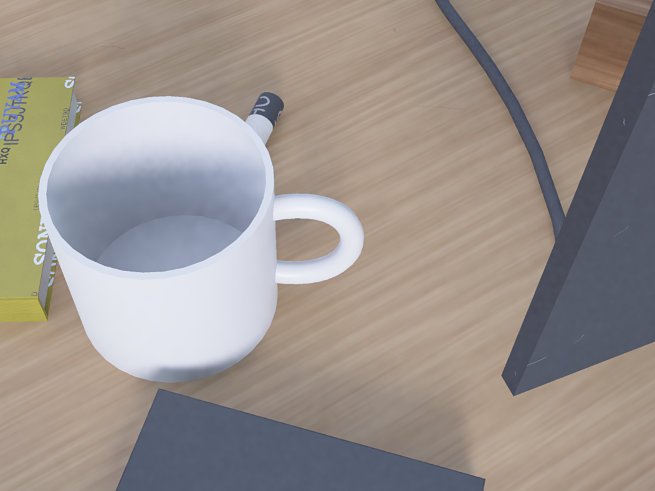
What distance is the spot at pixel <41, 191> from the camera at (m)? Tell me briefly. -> Somewhere near 0.341 m.
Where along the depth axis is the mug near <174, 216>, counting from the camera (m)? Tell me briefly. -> Roughly 0.433 m from the viewpoint.
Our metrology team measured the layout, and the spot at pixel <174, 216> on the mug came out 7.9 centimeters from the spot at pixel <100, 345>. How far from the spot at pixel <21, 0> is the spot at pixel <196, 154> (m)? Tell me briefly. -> 0.206 m
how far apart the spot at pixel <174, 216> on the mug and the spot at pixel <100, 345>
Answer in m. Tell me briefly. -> 0.079 m
